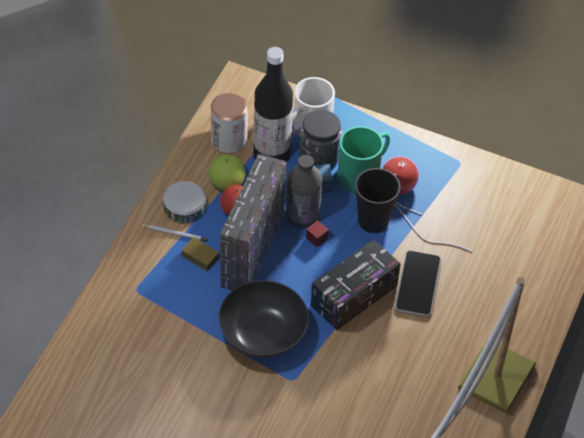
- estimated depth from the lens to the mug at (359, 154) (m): 3.33
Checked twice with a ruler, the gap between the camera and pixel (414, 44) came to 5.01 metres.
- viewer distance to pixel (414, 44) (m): 5.01
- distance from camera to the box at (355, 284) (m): 3.19
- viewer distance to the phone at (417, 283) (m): 3.29
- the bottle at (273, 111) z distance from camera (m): 3.32
